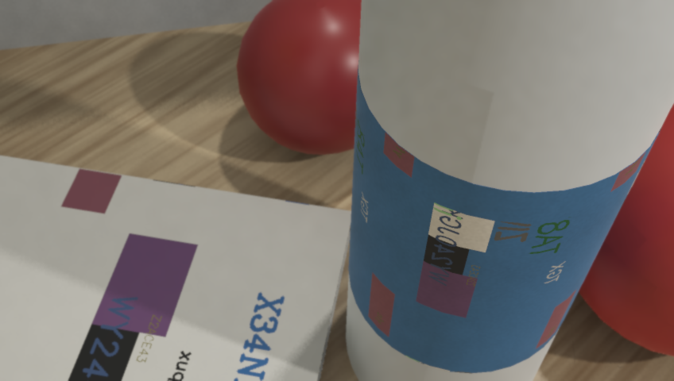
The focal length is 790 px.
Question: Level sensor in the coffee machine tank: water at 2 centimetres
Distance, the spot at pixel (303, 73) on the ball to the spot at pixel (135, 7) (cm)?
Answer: approx. 10.7 centimetres

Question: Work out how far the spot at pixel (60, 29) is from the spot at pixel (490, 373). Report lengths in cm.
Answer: approx. 22.3 centimetres

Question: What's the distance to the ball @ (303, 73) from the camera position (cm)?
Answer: approx. 24.9 centimetres

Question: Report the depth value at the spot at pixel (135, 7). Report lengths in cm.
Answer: approx. 31.9 centimetres

